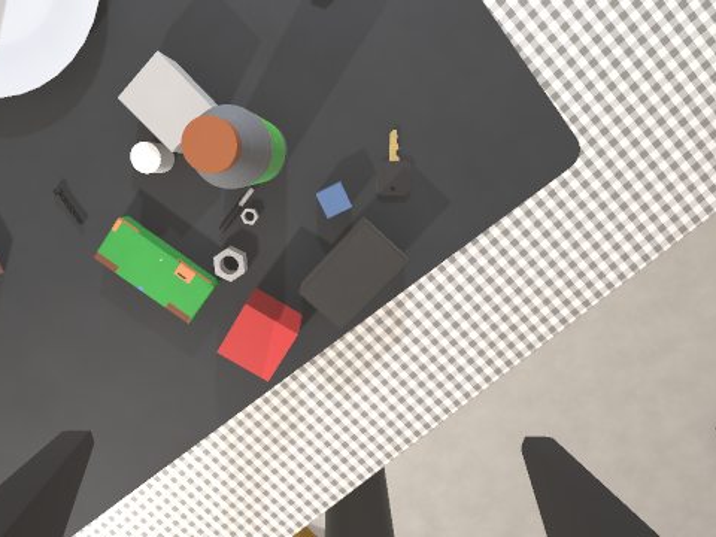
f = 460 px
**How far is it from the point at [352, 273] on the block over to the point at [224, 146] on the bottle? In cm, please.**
16.1

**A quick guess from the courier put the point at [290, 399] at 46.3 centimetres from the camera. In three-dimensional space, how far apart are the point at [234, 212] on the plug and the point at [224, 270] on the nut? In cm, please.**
5.2

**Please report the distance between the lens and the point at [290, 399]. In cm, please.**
43.3

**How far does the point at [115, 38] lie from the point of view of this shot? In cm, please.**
35.7

